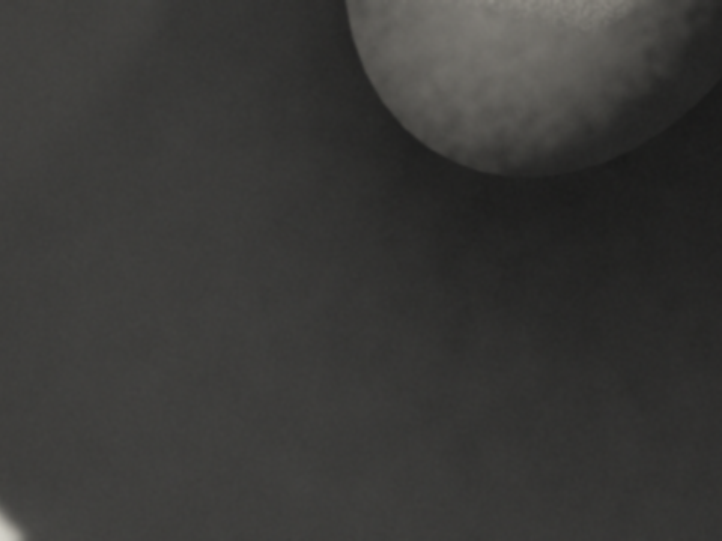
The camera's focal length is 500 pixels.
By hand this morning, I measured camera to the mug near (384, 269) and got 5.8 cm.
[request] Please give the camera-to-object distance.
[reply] 5.8 cm, going by the figure you gave.
